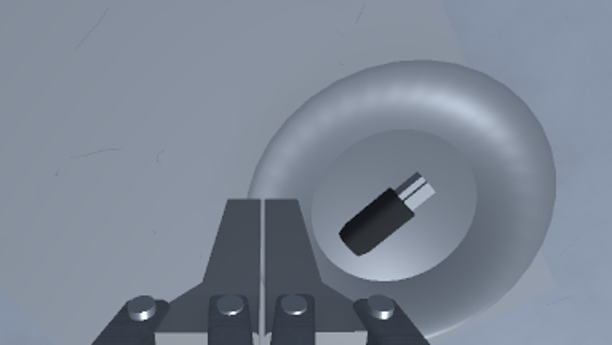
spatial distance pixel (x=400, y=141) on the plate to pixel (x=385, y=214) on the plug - 3.7 cm
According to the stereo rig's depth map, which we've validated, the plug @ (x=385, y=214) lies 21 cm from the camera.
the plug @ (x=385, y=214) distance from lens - 21 cm
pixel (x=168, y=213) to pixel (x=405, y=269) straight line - 13.3 cm
